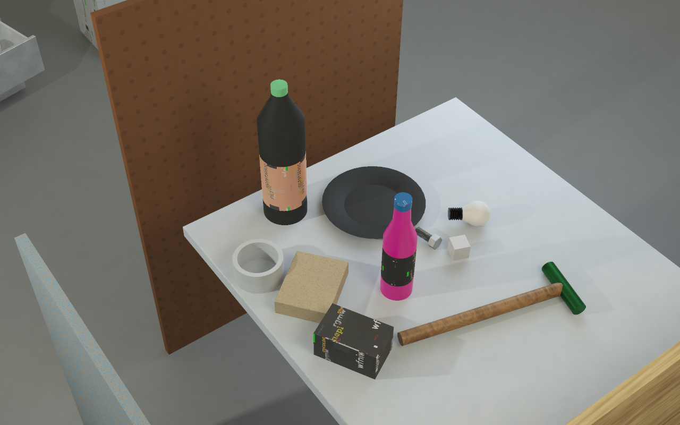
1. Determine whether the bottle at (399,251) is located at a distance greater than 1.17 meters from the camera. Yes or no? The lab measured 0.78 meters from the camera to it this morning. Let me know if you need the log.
No
